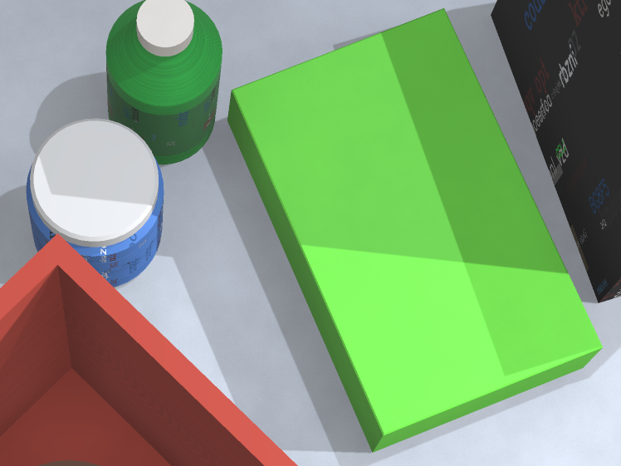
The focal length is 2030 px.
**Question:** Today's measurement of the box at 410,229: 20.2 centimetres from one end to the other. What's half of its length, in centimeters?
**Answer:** 10.1

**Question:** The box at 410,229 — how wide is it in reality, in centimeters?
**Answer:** 12.8

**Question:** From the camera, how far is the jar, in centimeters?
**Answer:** 100.7

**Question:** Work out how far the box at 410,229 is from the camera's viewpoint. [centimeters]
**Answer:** 104.4

